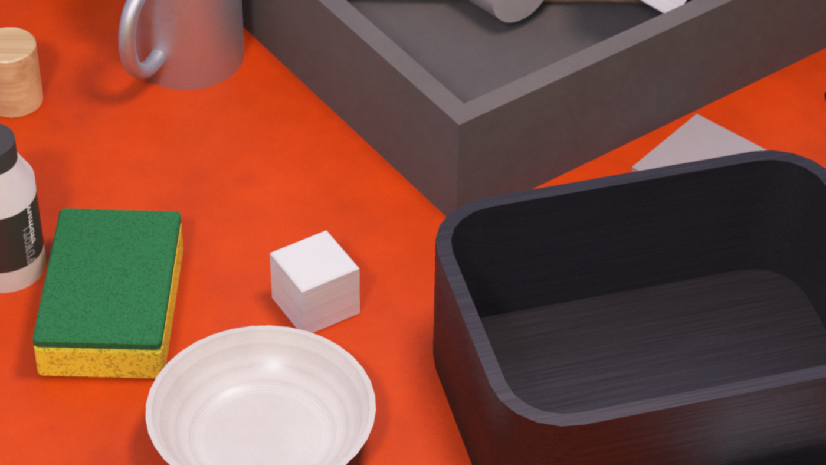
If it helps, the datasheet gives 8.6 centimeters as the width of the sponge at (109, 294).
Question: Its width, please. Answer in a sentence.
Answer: It's 8.6 centimeters.

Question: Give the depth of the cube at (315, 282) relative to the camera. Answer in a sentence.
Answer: The camera is 144.5 centimeters from the cube at (315, 282).

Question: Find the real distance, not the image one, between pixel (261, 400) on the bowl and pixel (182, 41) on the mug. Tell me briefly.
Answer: 33 centimeters

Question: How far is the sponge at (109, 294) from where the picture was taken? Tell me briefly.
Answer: Depth: 144.7 centimeters.

